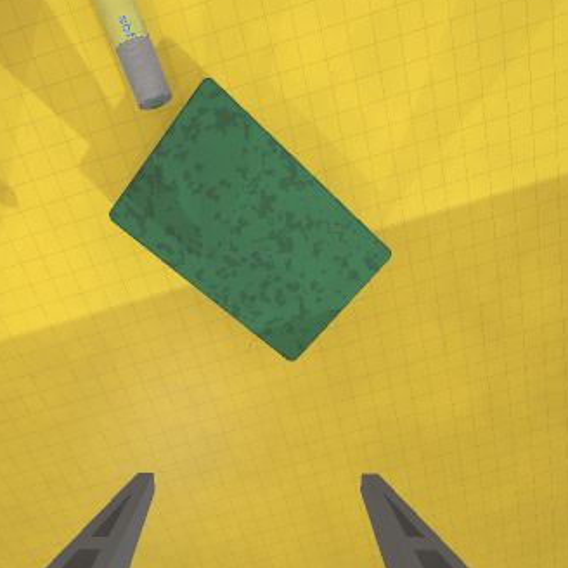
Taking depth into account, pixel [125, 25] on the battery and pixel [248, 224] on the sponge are 8.3 cm apart.
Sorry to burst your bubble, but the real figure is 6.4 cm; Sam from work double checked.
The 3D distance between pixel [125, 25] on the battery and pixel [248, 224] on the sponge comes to 6.4 cm.
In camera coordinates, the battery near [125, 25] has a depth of 11.6 cm.
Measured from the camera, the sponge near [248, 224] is 12 cm away.
